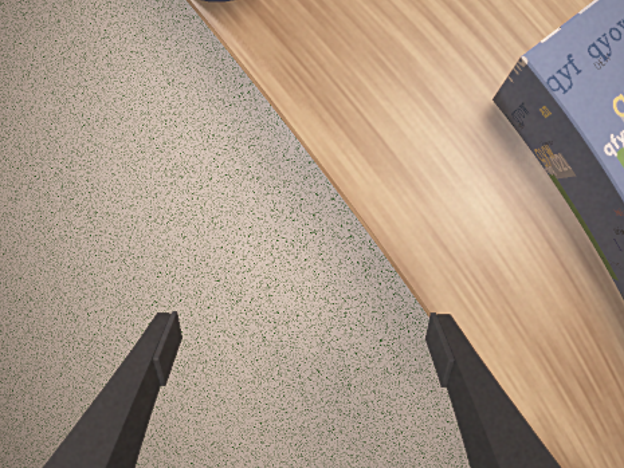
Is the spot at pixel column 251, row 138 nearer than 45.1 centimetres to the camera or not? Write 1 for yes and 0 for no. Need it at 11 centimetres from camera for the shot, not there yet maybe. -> 0
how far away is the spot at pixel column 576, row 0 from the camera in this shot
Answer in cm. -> 14.3 centimetres
